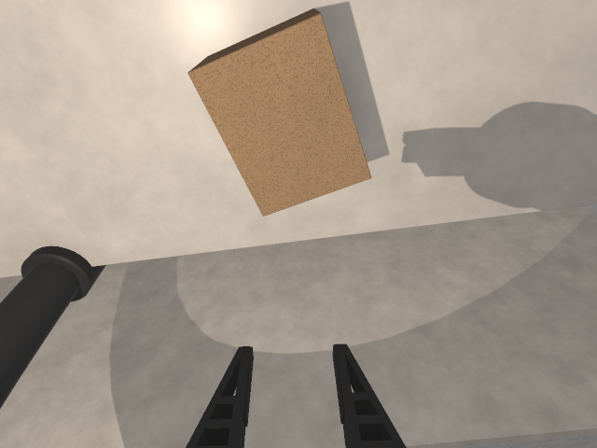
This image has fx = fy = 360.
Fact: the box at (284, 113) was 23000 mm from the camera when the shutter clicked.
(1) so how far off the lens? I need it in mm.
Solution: About 314 mm, going by the photo. Is 23000 mm a typo?
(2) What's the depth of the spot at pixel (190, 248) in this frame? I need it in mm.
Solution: 504 mm.
